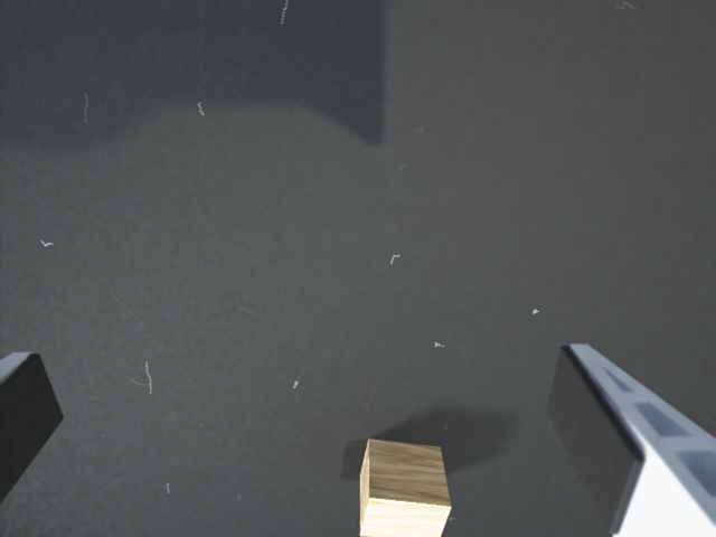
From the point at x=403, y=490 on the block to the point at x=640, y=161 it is 18 cm.
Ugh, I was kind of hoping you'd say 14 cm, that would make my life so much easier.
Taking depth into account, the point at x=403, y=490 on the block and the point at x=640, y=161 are 18 cm apart.
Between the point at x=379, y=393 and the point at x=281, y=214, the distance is 11 cm.
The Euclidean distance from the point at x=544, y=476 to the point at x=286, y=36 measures 26 cm.
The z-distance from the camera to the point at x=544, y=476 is 27 cm.
